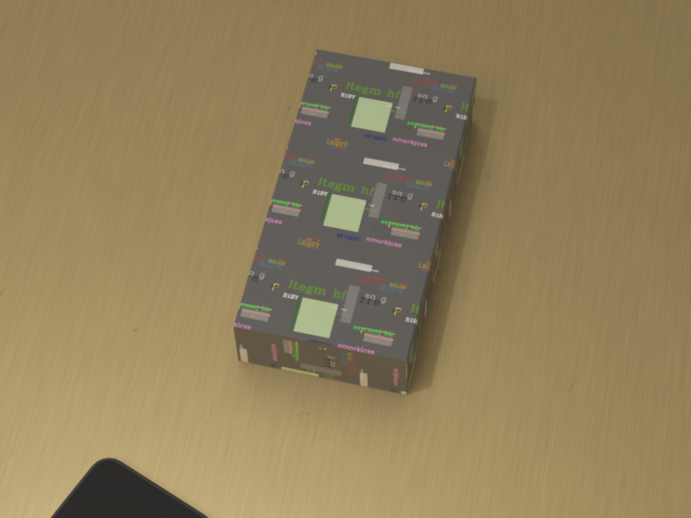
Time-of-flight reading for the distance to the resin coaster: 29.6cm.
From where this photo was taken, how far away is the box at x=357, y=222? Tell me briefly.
94.4cm.
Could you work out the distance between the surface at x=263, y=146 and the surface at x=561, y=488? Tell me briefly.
Approximately 25.5cm.
